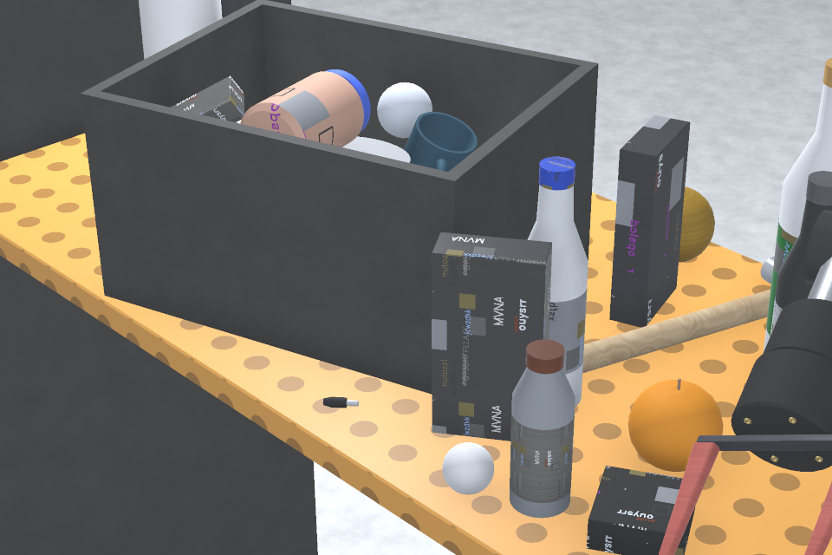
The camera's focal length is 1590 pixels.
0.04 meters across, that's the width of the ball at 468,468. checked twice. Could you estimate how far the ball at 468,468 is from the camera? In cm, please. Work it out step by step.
Real span ≈ 4.0 cm, as given
Endpoints: (442, 468), (493, 468)
Span in pixels = 493 - 442 = 51 px
Depth = focal length × real span / span in pixels = 1590 × 4.0 / 51 = 124.7 cm
